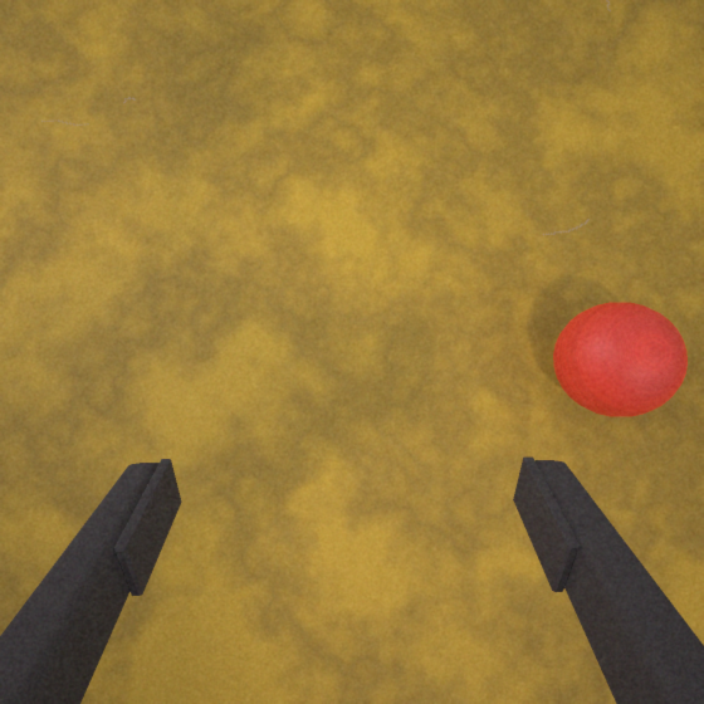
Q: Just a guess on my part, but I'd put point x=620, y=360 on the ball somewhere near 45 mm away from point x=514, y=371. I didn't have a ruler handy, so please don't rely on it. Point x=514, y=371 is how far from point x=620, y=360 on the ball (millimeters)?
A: 42 mm.
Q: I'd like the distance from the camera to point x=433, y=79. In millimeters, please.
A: 191 mm.
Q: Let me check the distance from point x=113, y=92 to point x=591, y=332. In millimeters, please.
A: 212 mm.
